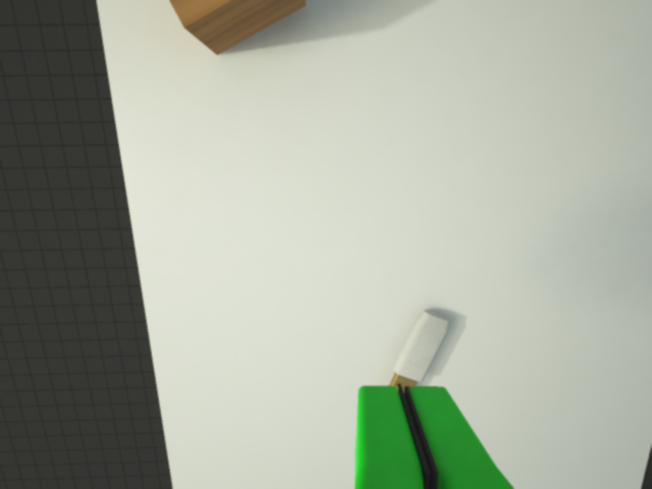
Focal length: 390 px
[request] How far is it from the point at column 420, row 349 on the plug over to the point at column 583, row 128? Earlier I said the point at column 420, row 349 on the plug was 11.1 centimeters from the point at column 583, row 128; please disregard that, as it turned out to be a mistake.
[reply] 13.2 centimeters
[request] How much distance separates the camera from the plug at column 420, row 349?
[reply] 20.1 centimeters
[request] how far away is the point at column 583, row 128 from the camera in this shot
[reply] 18.1 centimeters
